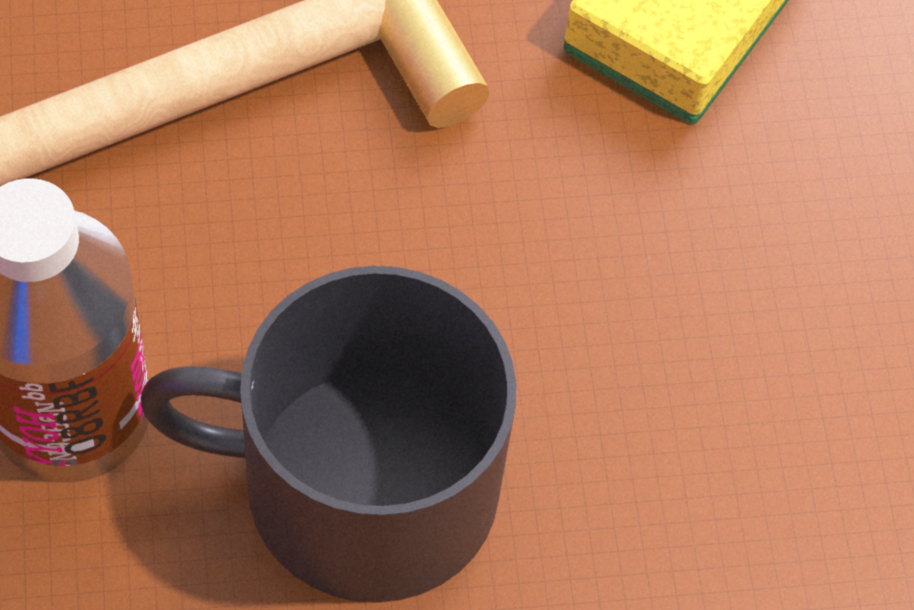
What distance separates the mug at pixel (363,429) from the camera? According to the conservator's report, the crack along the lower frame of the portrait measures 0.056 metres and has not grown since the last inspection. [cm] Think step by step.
Actual size: about 11.2 cm
Edges: (254, 521), (483, 311)
Size in pixels = sqrt((483 - 254)^2 + (521 - 311)^2) = 311 px
Focal length: about 2280 px
Distance from the camera = focal length * actual size / size in pixels = 2280 * 11.2 / 311 = 82.1 cm
